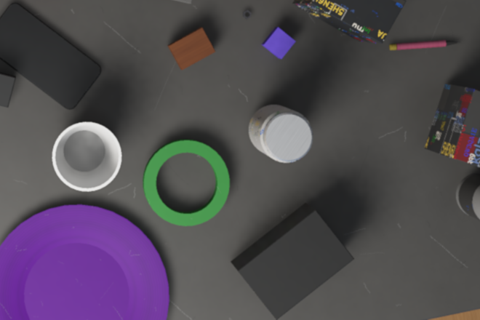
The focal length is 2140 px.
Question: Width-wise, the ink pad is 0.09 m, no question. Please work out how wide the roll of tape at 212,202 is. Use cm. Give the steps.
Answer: Depth ~ 264.0 cm
Edge pixels: (155, 151), (216, 212)
Size in pixels = sqrt((216 - 155)**2 + (212 - 151)**2) = 86 px
Physical size = depth * size in pixels / focal length = 264.0 * 86 / 2140 = 10.6 cm
